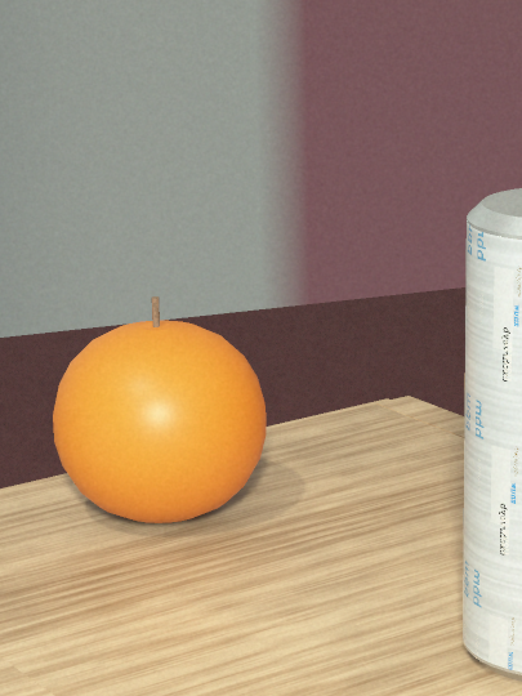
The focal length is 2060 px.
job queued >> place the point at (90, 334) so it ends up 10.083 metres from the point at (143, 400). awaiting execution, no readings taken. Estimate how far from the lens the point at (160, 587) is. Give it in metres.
About 0.655 metres.
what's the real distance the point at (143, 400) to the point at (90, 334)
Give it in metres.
About 4.643 metres.
